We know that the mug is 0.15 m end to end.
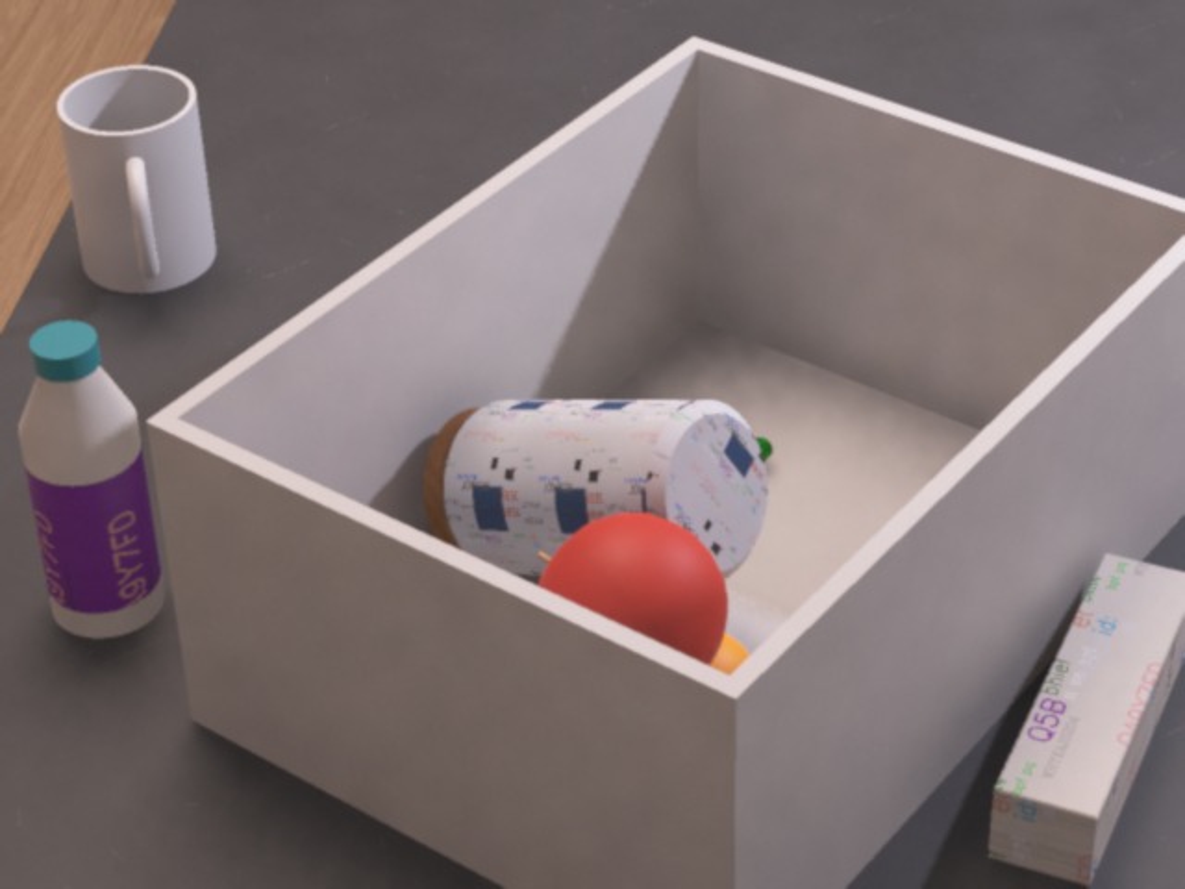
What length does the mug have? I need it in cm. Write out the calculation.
Real size = 15.0 cm (as stated)
Answer: 15.0 cm
